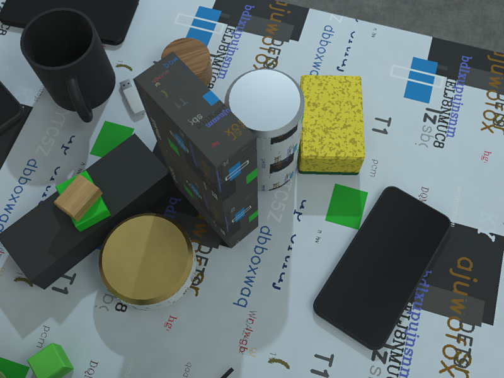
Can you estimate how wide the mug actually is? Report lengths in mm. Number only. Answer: 70
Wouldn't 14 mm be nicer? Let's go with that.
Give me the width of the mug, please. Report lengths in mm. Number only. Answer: 70
